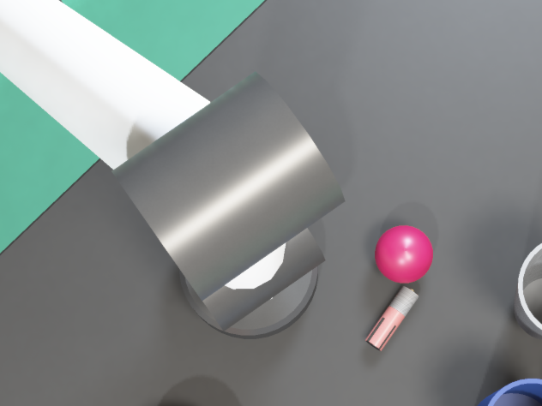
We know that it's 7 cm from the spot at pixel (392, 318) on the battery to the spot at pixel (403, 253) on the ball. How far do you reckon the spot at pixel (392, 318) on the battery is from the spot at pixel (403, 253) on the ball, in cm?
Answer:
7
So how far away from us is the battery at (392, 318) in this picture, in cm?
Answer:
142.5
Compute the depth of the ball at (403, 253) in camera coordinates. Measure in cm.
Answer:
139.9
